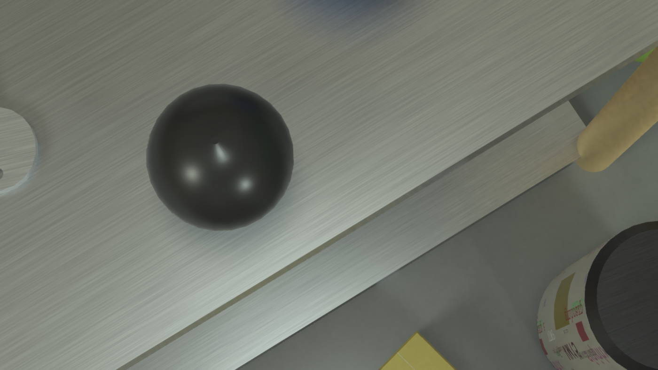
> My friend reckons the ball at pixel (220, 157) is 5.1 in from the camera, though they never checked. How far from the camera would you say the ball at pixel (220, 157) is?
It's roughly 13.6 in from the lens.
